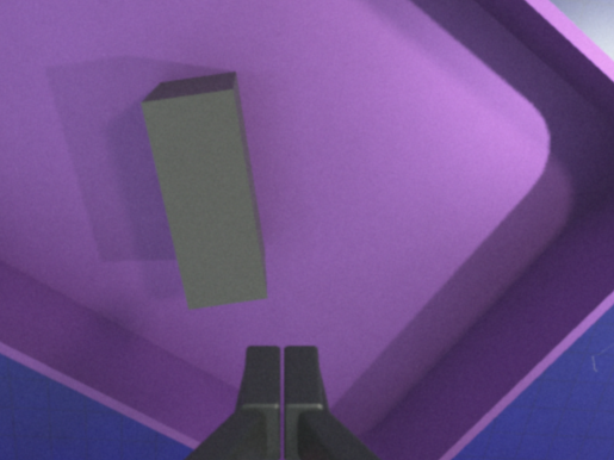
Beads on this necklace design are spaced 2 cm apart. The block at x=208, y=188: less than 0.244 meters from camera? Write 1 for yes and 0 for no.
1
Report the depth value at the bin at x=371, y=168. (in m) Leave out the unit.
0.255
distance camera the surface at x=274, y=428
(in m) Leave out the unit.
0.119
